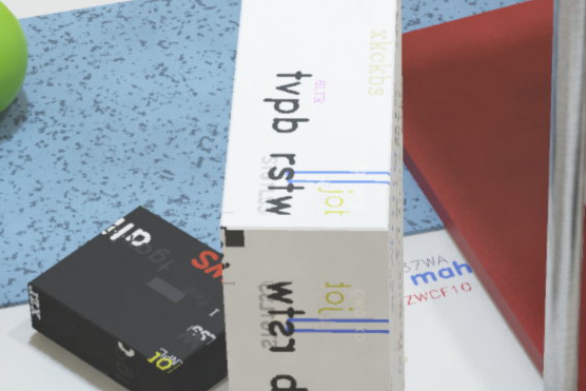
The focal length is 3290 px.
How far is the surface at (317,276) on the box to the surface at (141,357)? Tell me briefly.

About 31.1 cm.

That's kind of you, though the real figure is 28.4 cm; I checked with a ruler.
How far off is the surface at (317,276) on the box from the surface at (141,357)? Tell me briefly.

It comes to 28.4 cm.

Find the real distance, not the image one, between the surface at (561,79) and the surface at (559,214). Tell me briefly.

I get 6.2 cm.

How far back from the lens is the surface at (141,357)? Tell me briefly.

That's 126 cm.

